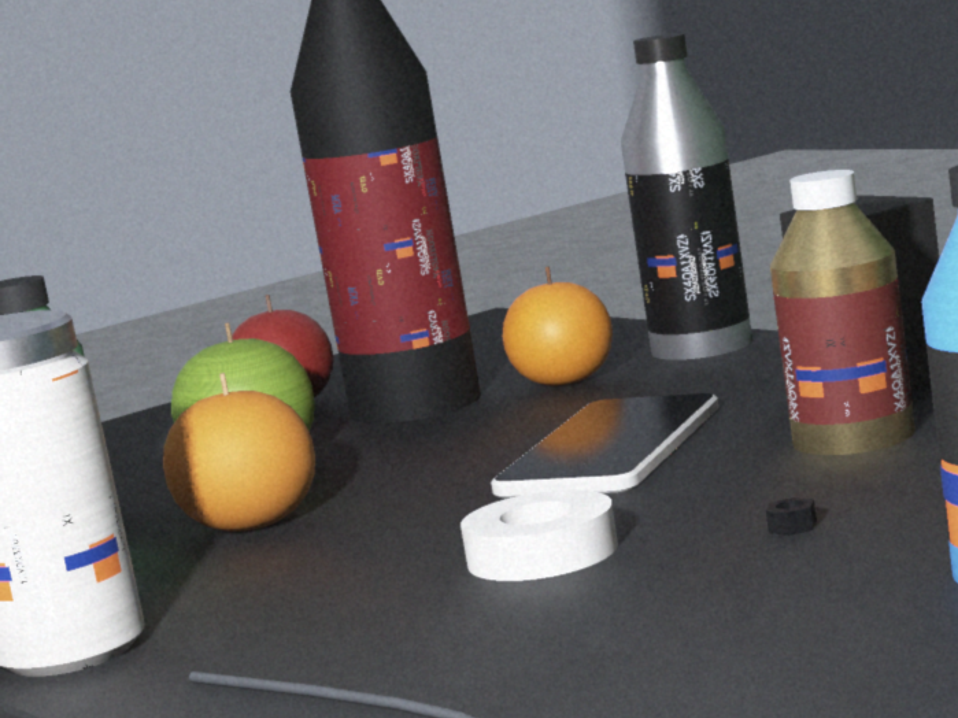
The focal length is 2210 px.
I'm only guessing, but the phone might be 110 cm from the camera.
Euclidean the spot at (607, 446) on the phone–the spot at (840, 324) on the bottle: 13.8 cm
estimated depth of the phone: 108.4 cm
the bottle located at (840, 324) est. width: 5.8 cm
